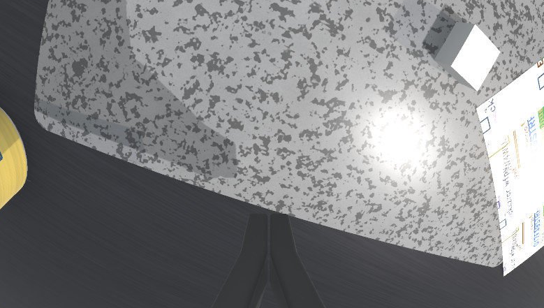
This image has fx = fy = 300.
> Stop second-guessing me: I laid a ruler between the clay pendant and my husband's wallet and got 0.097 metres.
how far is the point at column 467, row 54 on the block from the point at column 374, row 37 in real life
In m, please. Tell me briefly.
~0.048 metres
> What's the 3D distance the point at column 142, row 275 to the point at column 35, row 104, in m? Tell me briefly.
About 0.144 metres apart.
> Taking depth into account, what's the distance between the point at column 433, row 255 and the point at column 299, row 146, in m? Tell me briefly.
I get 0.148 metres.
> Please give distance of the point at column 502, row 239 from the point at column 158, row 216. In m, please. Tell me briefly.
Roughly 0.277 metres.
